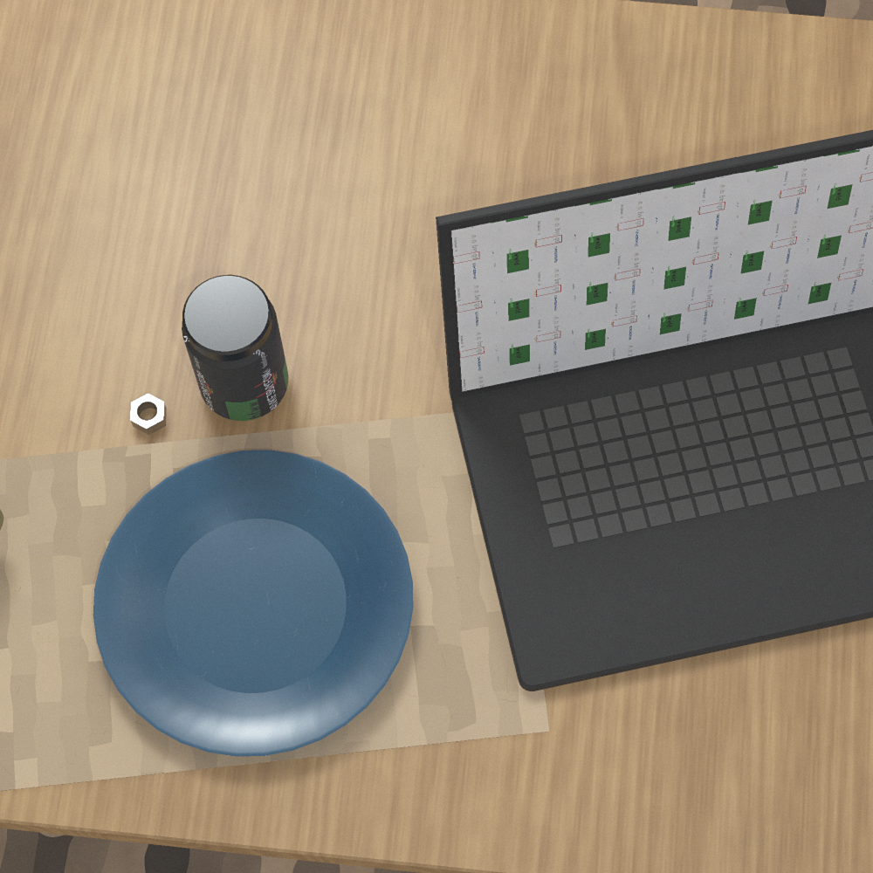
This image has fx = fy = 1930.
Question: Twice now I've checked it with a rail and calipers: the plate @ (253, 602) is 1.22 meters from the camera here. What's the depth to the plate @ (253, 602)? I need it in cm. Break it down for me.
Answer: Depth ≈ 122.0 cm (given)
Answer: 122.0 cm
